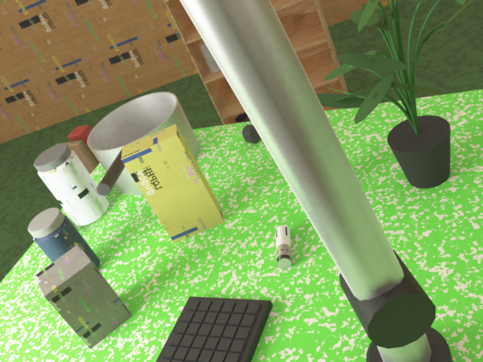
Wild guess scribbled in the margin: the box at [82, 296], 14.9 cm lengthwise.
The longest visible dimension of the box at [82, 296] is 13.3 cm.
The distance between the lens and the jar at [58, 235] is 87.4 cm.
